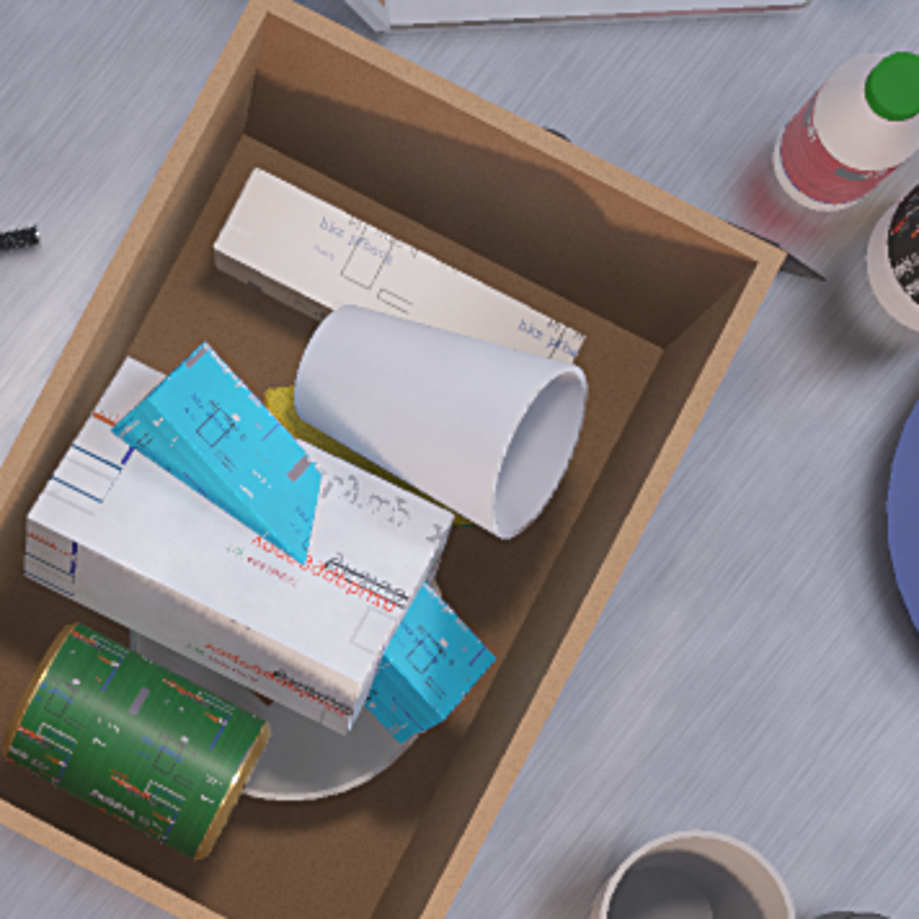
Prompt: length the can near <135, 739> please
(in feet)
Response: close to 0.4ft

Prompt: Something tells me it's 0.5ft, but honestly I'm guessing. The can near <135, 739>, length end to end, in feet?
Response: Probably 0.4ft.

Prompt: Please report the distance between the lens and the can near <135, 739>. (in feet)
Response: Approximately 4.5ft.

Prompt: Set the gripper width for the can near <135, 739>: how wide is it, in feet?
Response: Around 0.2ft across.

